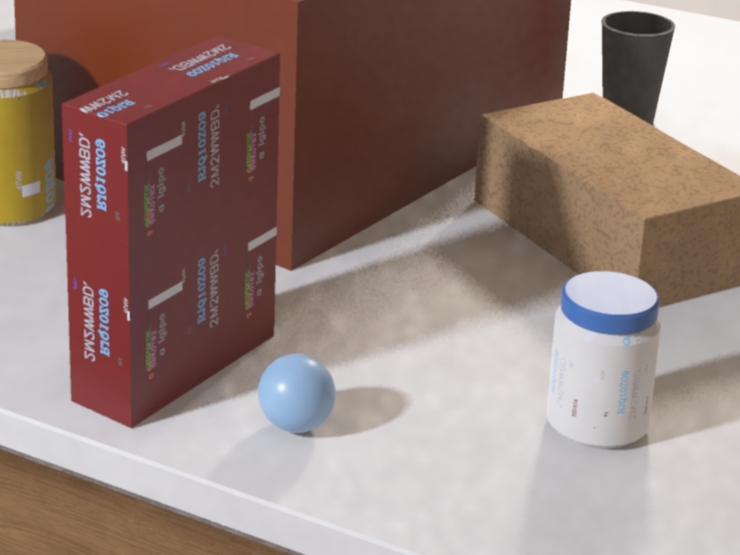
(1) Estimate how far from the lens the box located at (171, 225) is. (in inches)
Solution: 47.5
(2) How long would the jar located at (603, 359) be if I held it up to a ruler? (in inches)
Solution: 4.5
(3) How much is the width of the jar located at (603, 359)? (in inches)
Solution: 2.6
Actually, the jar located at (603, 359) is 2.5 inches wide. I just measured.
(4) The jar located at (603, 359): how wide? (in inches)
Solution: 2.5
